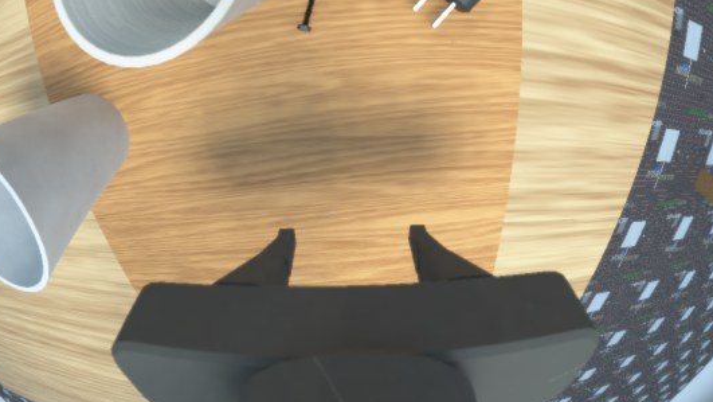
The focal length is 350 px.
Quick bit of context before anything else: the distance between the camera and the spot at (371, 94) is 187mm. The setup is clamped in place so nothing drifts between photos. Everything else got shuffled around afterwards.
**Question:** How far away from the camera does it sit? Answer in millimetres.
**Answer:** 187mm

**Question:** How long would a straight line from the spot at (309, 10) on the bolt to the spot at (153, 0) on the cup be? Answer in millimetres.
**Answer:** 76mm

